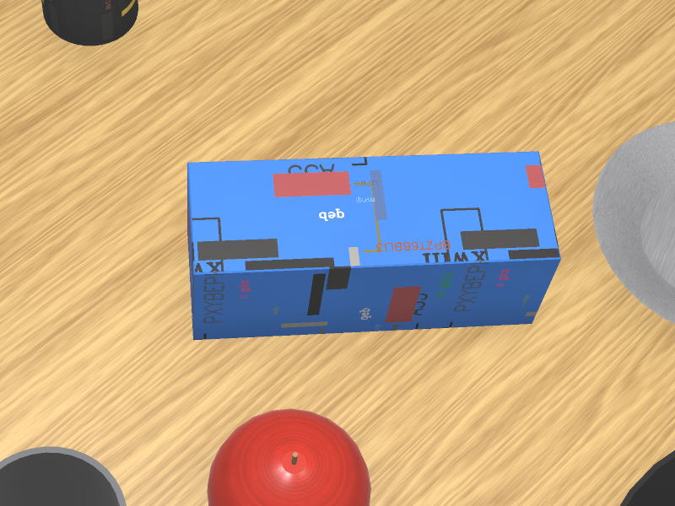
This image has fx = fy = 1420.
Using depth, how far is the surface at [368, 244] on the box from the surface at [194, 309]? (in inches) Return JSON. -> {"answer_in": 4}
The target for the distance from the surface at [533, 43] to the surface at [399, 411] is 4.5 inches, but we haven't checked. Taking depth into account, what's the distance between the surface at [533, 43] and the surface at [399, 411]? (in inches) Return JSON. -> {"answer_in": 11.3}
